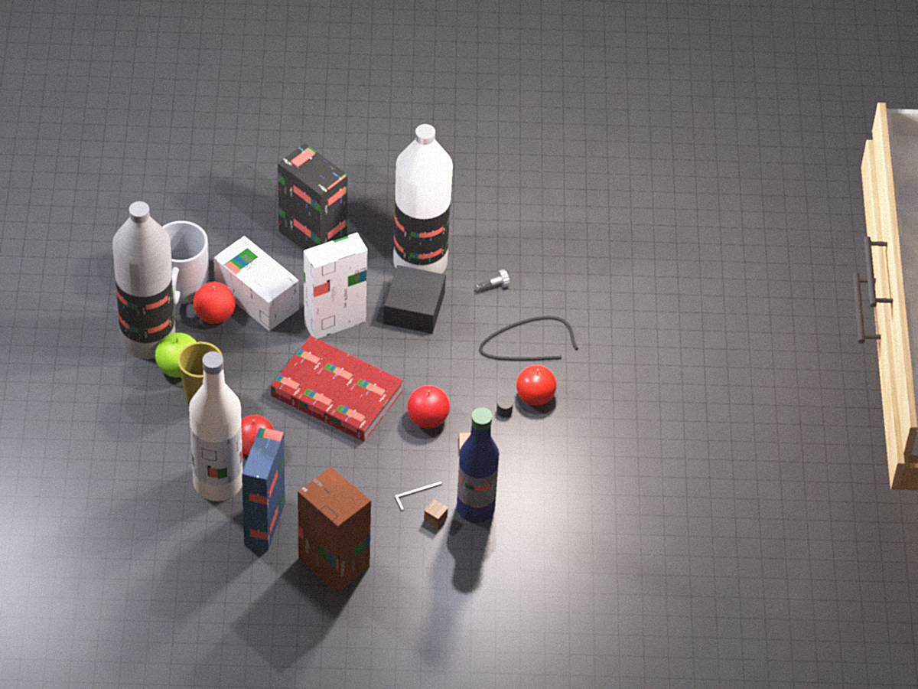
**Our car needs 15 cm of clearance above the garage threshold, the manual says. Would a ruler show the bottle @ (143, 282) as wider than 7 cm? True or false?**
True.

